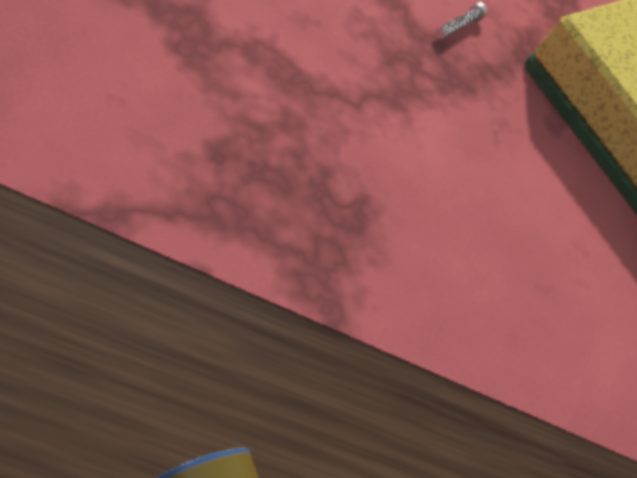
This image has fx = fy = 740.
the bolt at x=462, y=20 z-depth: 27 centimetres
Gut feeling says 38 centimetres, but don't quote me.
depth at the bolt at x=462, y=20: 27 centimetres
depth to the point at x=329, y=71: 24 centimetres
